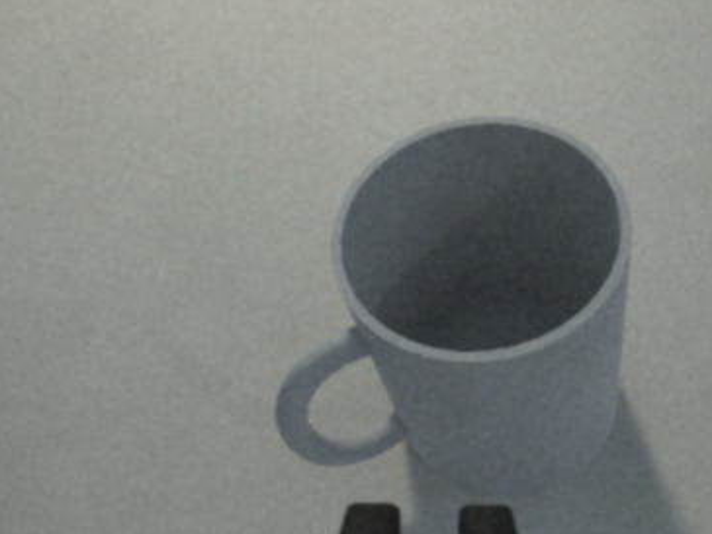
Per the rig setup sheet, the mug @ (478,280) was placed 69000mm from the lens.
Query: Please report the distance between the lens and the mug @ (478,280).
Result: That 69000mm doesn't fit this picture. I'd estimate 327mm.
